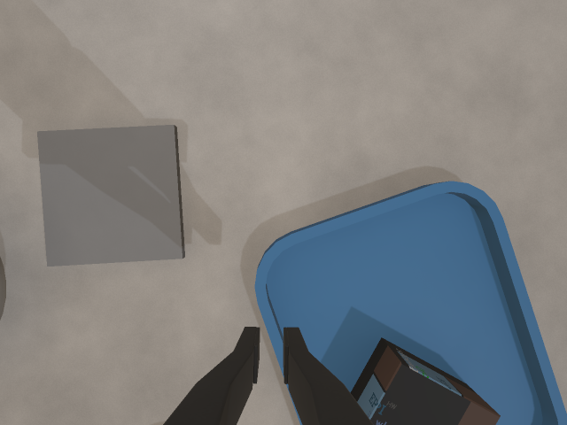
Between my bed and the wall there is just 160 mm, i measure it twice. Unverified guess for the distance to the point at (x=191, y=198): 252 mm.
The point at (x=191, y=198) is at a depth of 226 mm.
